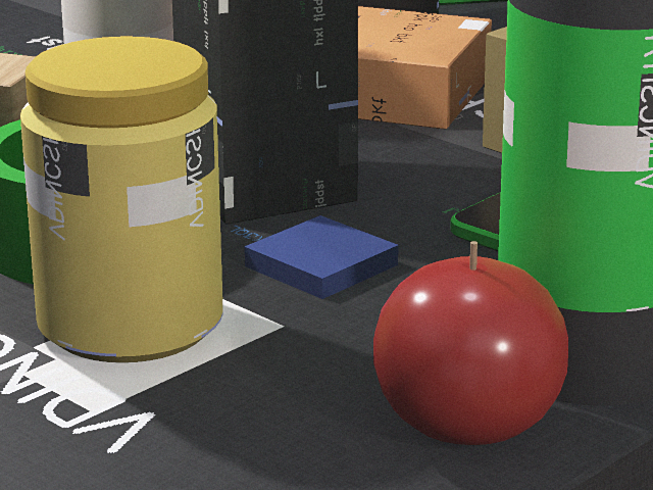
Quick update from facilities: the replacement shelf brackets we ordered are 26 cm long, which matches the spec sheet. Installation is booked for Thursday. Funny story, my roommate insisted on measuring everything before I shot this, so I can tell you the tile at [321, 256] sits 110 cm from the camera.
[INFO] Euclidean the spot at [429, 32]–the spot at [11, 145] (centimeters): 38.5
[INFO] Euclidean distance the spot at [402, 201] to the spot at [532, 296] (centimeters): 33.3
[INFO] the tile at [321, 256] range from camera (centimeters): 110
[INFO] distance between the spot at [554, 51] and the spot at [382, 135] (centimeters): 44.6
